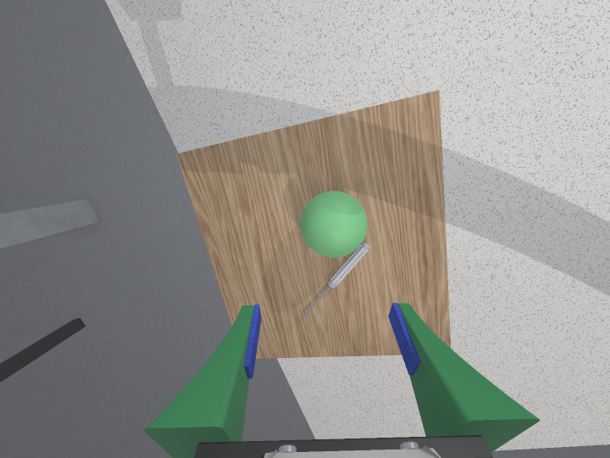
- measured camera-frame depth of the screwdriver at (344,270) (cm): 31
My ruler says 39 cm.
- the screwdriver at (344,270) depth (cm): 39
